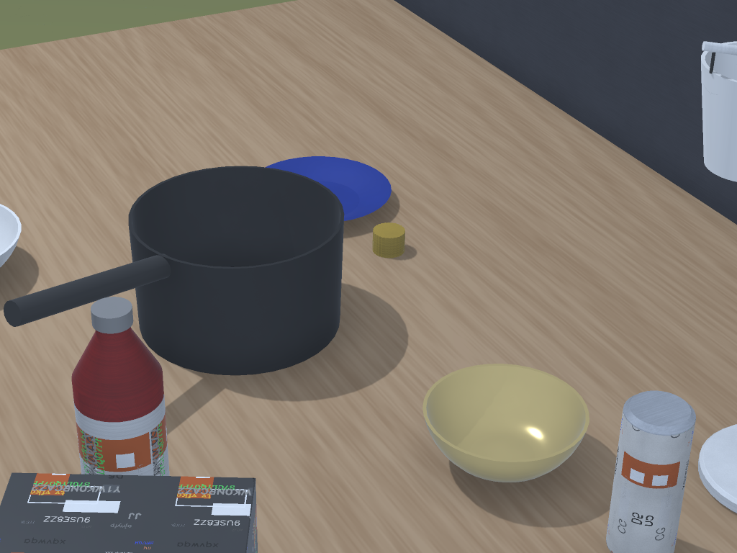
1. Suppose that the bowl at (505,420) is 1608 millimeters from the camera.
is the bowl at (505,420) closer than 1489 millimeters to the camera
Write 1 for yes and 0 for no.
0
